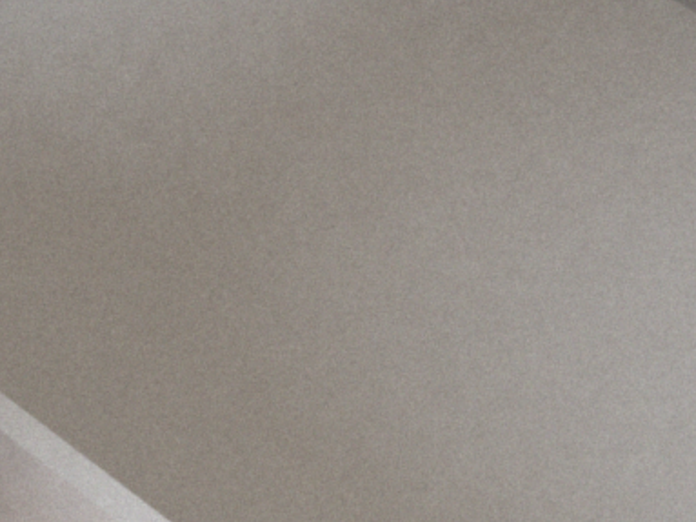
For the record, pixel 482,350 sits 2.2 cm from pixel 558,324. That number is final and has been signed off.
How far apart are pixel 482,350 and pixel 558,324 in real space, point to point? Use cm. 2.2 cm
